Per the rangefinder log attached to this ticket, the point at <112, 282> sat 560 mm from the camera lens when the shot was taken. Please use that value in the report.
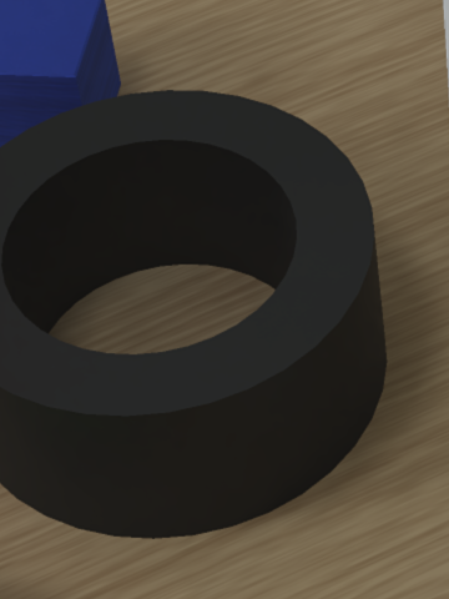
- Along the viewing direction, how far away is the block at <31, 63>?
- 570 mm
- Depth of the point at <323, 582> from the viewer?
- 495 mm
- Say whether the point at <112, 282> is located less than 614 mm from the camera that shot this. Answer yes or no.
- yes
